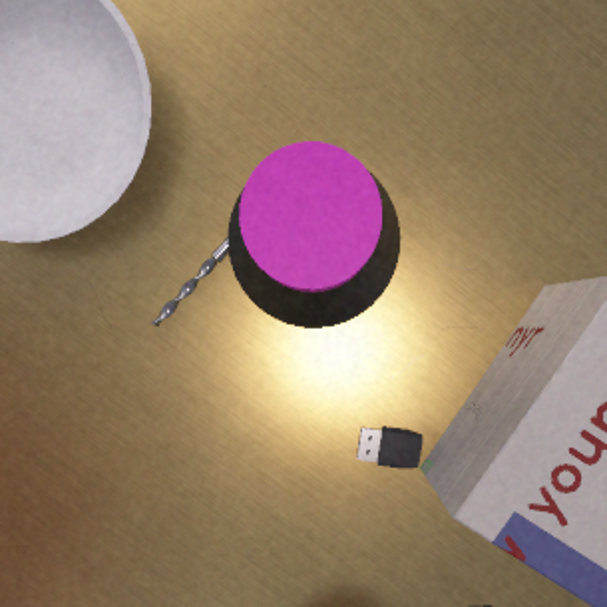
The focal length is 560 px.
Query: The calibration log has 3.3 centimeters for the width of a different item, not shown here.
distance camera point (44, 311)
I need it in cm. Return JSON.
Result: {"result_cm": 24.8}
